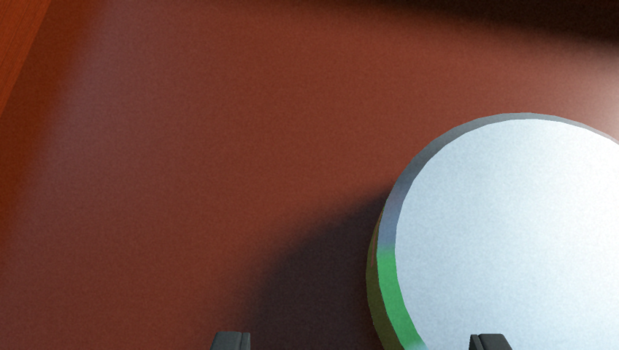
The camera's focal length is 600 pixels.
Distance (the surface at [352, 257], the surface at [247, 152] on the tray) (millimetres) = 48
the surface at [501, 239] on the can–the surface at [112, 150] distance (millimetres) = 123
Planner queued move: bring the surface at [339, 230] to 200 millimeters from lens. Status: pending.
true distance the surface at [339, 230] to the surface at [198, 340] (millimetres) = 53
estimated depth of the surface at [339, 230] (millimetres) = 185
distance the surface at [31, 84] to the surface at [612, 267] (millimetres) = 186
